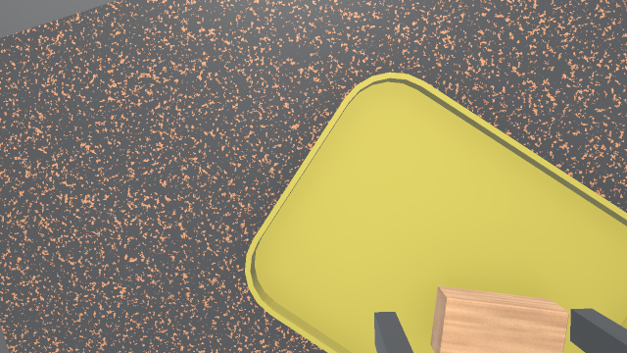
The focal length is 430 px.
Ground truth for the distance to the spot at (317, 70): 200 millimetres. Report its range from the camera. That's 200 millimetres.
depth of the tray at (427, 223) The camera is 199 millimetres from the tray at (427, 223).
